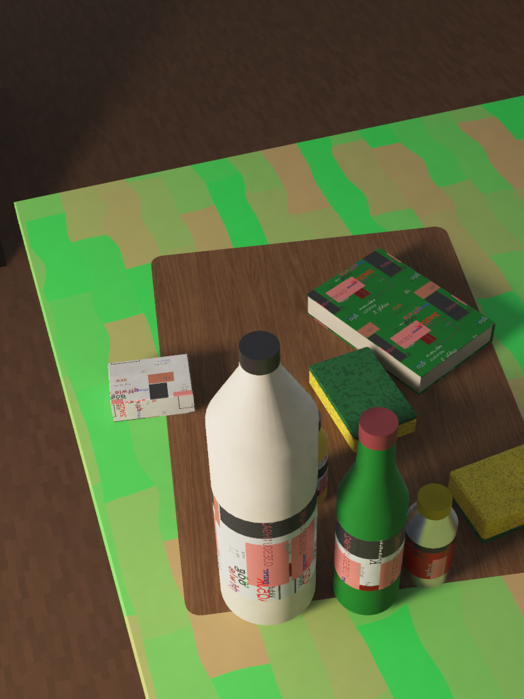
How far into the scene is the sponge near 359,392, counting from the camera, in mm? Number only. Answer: 1141
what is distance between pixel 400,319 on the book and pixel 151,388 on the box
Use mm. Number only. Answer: 287
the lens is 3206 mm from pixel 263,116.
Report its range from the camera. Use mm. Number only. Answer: 3206
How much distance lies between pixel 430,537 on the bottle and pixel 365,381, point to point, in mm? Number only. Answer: 242
